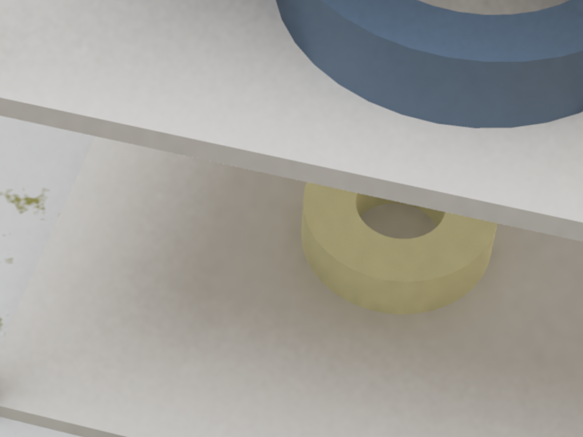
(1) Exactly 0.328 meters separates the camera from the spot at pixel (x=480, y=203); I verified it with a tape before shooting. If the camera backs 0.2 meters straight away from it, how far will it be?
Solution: 0.528 meters
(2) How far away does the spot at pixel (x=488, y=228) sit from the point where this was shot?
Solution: 0.465 meters
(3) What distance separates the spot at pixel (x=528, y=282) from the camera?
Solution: 0.473 meters
